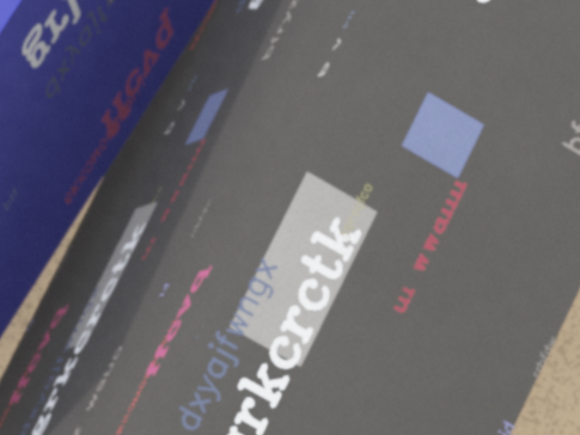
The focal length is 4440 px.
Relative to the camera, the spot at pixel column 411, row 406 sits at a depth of 85 cm.
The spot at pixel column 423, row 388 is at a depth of 85 cm.
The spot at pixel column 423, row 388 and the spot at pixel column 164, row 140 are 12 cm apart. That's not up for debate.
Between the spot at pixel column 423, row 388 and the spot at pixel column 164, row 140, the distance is 12 cm.
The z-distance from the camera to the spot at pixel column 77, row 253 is 94 cm.
